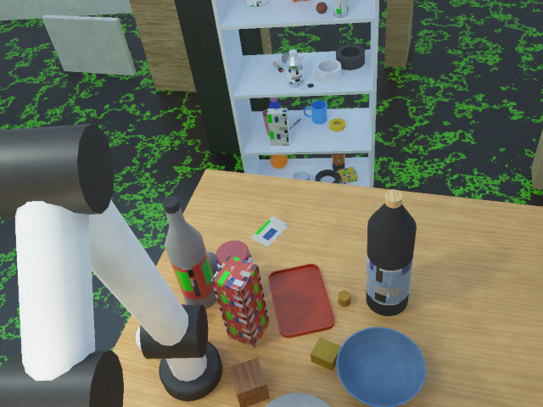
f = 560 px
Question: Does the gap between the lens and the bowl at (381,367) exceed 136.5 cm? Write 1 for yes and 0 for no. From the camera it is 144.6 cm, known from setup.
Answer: 1

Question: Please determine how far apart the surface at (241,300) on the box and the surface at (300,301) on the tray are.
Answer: 29.2 cm

